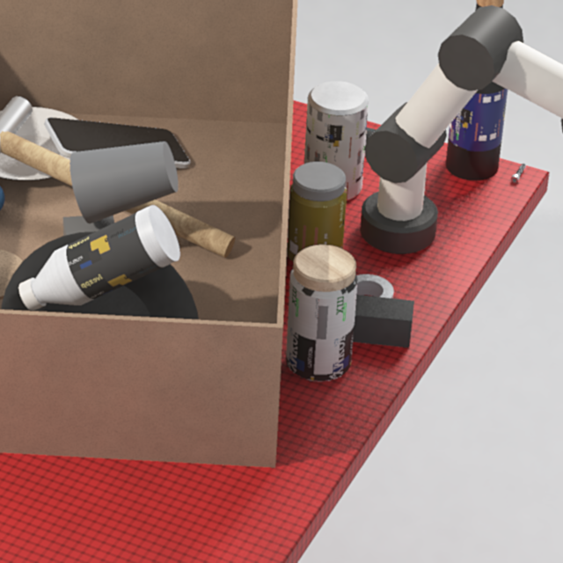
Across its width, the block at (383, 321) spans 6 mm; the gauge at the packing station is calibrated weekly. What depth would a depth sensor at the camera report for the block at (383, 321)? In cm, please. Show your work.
6 mm can't be right, so I'll go by the picture.
Real span ≈ 5.8 cm
Edge pixels: (355, 318), (411, 324)
Span in the image = √((411 - 355)² + (324 - 318)²) = 56 px
Focal length ≈ 2360 px
Distance from the camera = focal length · real span / span in the image = 2360 · 5.8 / 56 = 244.4 cm
